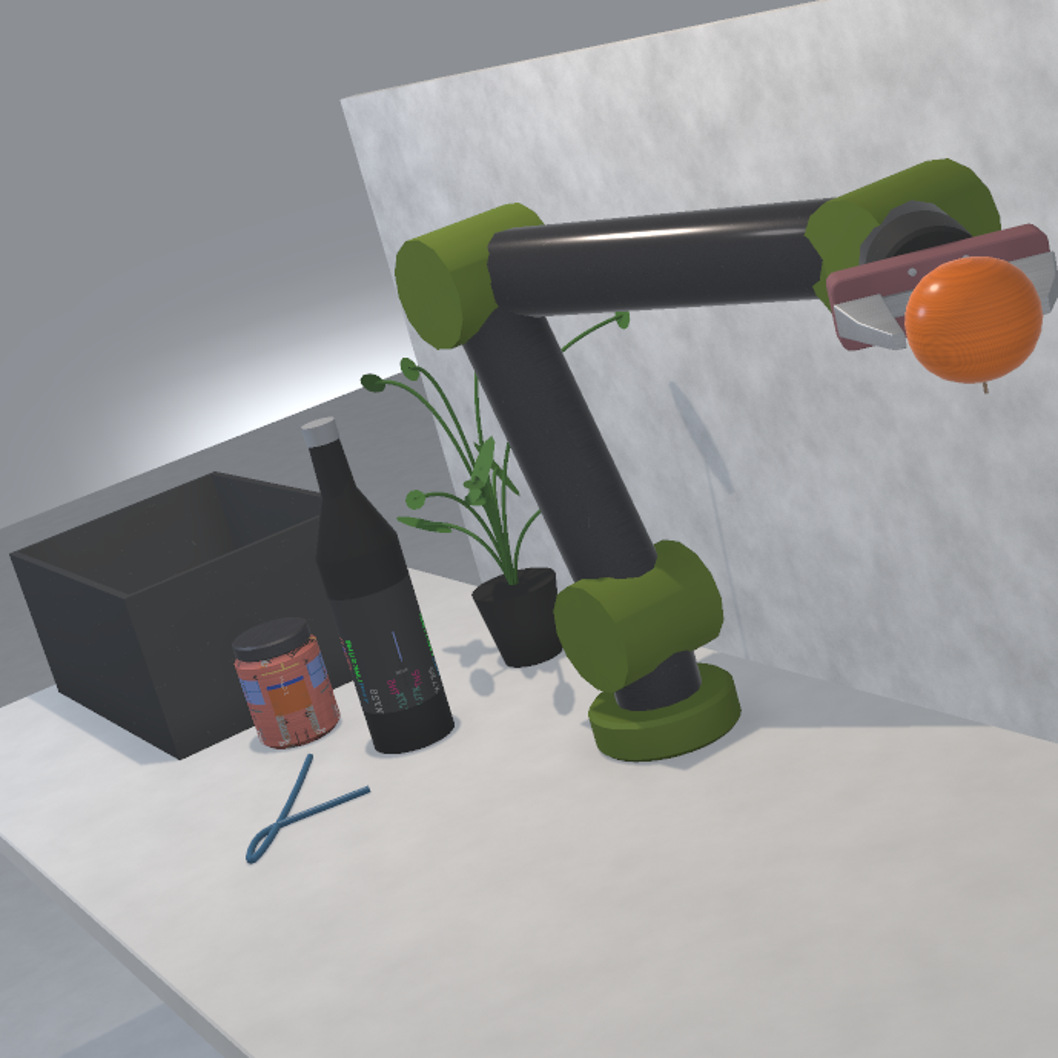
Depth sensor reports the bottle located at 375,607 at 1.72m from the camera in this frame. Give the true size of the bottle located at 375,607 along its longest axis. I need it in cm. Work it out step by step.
Depth = 172.0 cm (given)
Opposite edges: (317, 419), (418, 748)
Apparent size = √((418 − 317)² + (748 − 419)²) = 344 px
Focal length ≈ 1980 px
Physical size = depth × apparent size ÷ focal length = 172.0 × 344 ÷ 1980 = 29.9 cm
